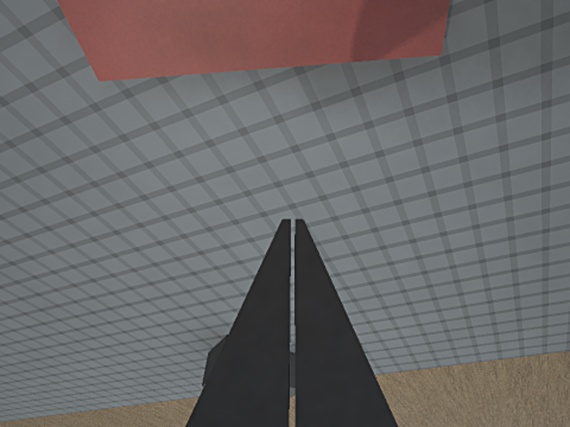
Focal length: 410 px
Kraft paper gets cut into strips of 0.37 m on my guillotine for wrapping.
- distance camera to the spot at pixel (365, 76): 0.135 m.
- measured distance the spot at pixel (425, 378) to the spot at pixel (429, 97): 2.869 m.
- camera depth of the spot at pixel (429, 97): 0.139 m.
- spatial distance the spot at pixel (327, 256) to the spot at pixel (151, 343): 0.168 m.
